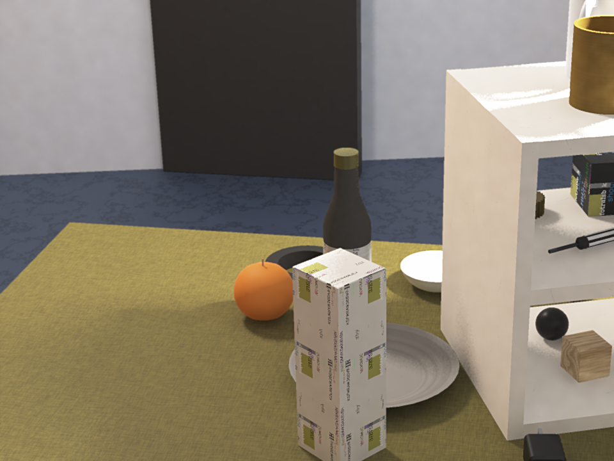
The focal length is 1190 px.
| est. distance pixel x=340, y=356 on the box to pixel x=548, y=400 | 11in |
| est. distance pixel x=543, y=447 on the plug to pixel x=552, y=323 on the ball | 9.6in |
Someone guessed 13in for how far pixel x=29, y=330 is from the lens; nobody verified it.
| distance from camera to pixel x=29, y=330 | 60.6in |
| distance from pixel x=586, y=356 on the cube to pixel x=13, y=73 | 142.1in |
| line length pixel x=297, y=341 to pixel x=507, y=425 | 9.7in |
